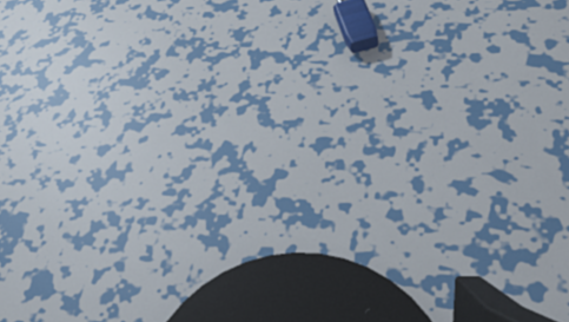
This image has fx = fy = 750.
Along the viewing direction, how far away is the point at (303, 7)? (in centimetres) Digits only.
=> 34.5
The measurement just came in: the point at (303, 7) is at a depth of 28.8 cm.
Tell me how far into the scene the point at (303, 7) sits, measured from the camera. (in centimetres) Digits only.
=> 28.8
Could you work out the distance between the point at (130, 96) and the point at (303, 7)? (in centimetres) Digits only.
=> 7.5
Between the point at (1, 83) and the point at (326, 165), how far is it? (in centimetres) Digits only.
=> 14.3
